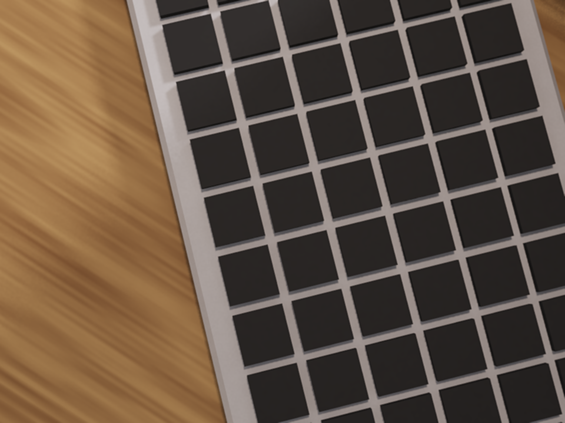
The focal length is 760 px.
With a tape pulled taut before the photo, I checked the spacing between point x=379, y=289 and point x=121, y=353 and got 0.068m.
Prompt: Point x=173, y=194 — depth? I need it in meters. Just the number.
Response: 0.189

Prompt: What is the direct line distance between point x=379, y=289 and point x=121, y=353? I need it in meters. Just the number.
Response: 0.068

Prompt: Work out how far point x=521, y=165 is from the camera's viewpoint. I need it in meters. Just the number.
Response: 0.188

